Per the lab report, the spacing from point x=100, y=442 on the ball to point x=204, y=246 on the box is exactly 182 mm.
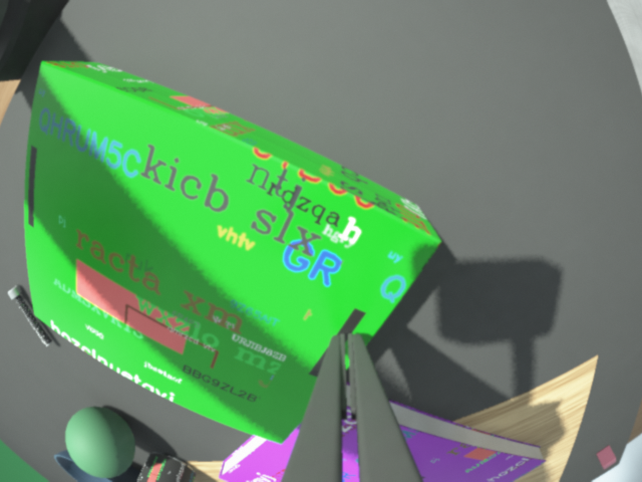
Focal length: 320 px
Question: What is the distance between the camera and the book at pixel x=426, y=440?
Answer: Depth: 137 mm.

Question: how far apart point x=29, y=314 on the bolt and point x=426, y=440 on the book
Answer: It comes to 249 mm.

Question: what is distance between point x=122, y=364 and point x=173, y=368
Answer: It comes to 27 mm.

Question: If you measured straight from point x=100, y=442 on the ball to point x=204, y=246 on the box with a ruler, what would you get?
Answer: It comes to 182 mm.

